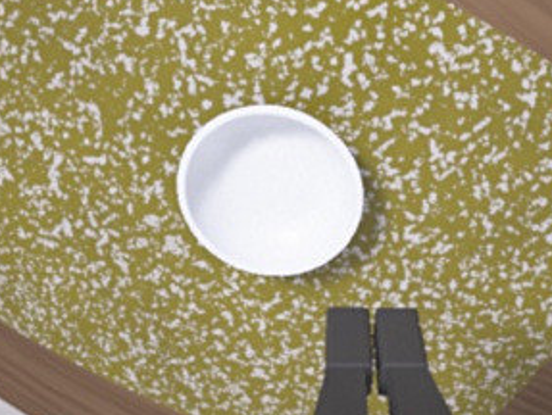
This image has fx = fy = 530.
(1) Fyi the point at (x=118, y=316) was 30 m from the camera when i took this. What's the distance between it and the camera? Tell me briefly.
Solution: Roughly 30 cm. The 30 m figure must have the wrong number or unit.
